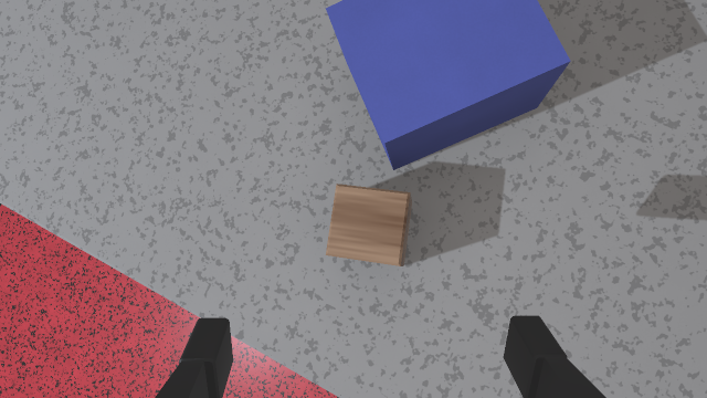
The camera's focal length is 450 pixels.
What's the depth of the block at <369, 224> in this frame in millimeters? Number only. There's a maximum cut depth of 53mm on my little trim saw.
187
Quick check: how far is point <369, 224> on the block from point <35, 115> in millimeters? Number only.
213
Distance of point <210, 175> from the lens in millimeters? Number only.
237
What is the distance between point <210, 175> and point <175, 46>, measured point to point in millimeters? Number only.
78
